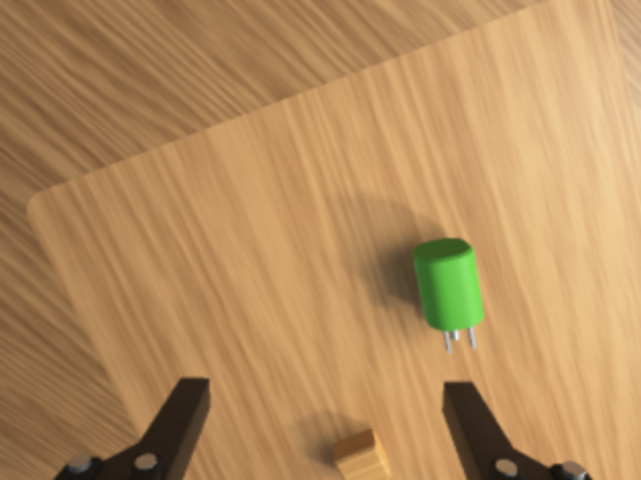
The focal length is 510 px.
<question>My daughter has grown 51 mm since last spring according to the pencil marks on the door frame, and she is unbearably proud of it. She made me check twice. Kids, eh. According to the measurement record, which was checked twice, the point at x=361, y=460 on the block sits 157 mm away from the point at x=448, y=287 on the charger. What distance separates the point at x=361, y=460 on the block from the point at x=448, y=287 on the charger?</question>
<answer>157 mm</answer>
